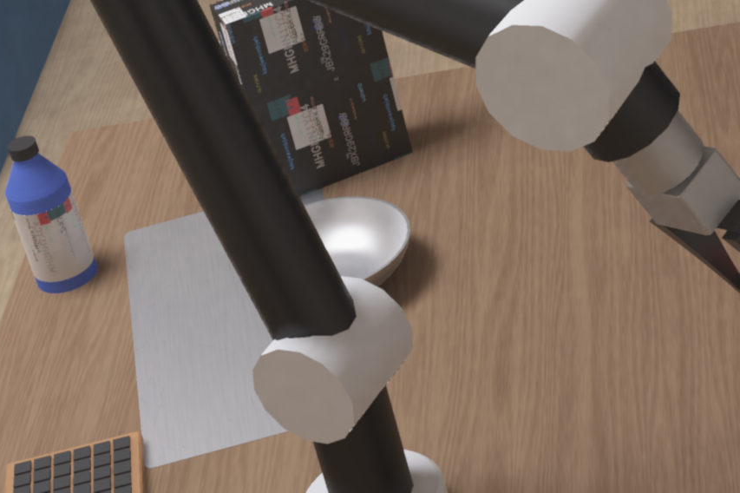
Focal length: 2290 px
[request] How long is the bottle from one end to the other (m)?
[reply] 0.17
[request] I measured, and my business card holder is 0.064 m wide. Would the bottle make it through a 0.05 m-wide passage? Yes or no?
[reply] No.
